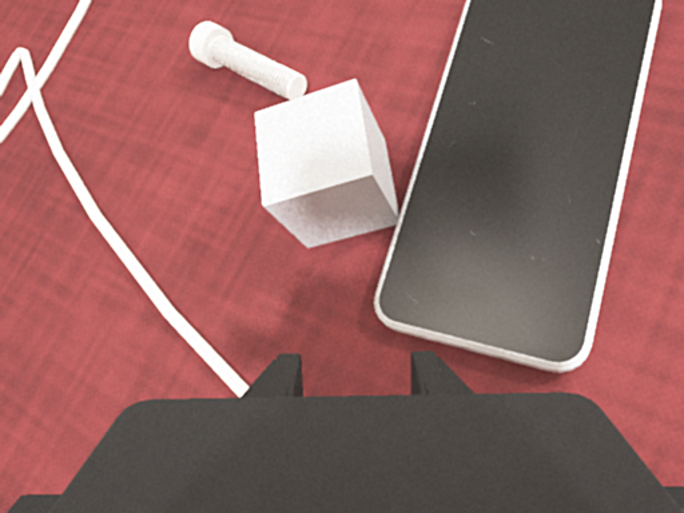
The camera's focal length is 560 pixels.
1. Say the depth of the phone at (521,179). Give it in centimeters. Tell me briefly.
Depth: 19.4 centimetres.
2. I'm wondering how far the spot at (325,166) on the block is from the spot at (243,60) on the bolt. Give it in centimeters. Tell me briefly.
9.4 centimetres or so.
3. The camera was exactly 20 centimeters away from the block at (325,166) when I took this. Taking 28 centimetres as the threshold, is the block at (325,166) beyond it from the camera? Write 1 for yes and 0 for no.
0
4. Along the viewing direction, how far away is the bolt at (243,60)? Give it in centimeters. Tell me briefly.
The depth is 27 centimetres.
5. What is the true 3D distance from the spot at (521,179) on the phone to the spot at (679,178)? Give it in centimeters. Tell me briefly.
I get 5.5 centimetres.
